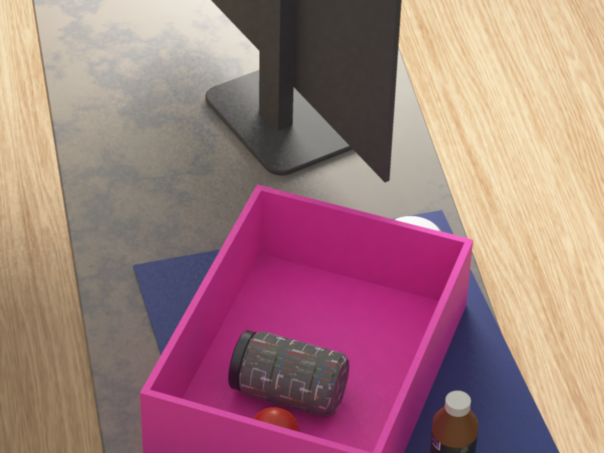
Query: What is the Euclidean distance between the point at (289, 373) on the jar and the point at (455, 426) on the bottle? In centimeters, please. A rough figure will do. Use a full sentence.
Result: The direct distance between the point at (289, 373) on the jar and the point at (455, 426) on the bottle works out to 23 centimeters.
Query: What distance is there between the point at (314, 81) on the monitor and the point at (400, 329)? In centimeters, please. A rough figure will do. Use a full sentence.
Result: In the real scene, the point at (314, 81) on the monitor and the point at (400, 329) are separated by 40 centimeters, point to point.
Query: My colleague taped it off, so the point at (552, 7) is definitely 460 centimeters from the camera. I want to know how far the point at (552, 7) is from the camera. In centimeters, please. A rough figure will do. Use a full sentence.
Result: Seen from the camera, the point at (552, 7) lies at a depth of 460 centimeters.
